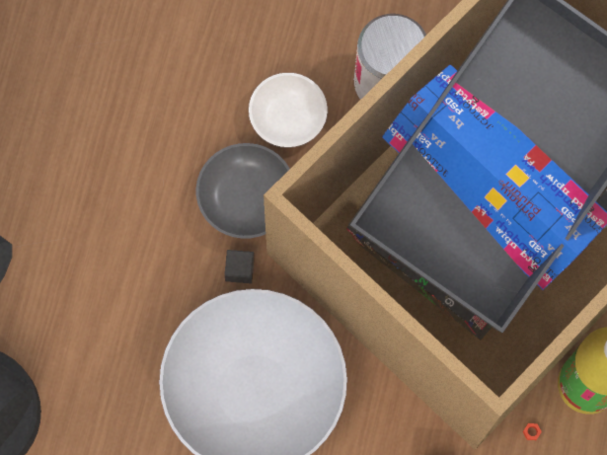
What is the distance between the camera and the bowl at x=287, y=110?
6 feet
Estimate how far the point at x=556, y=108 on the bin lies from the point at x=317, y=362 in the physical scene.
1.2 feet
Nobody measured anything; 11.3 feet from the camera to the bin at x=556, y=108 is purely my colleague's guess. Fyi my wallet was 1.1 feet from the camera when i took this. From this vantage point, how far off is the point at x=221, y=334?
5.8 feet
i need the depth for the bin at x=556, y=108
5.3 feet
